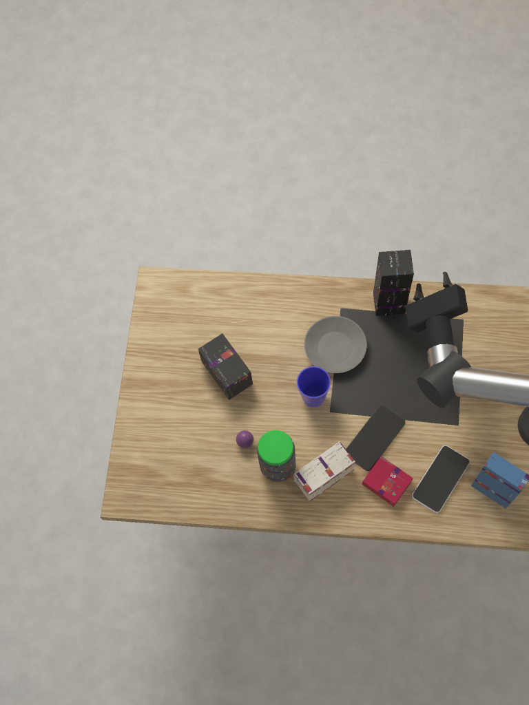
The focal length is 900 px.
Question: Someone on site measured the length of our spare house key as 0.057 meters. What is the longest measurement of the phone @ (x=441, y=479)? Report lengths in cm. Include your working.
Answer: Distance from the camera ≈ 211.2 cm
Edge pixels: (424, 505), (457, 452)
Apparent size = √((457 - 424)² + (505 - 452)²) = 62 px
Actual size = distance from the camera · apparent size / focal length = 211.2 · 62 / 900 = 14.5 cm
